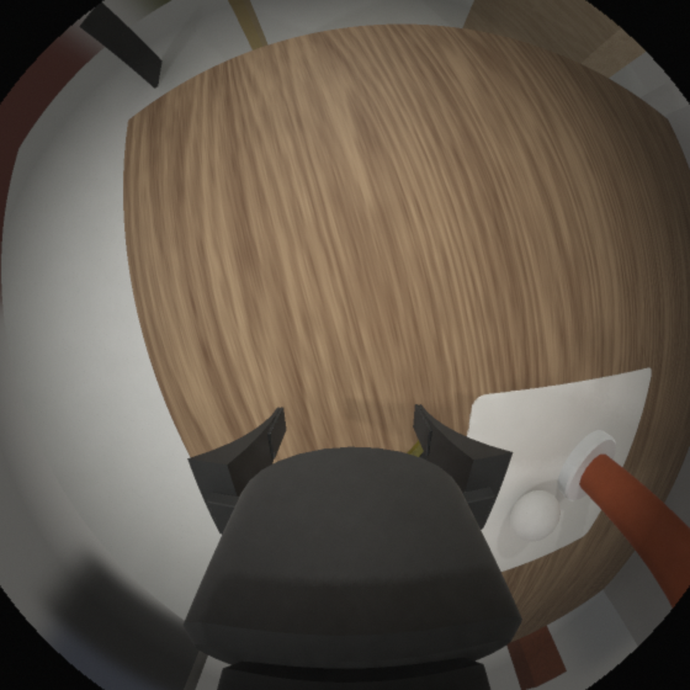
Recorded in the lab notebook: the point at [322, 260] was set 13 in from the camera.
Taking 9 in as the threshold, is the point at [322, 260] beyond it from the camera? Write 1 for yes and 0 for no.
1
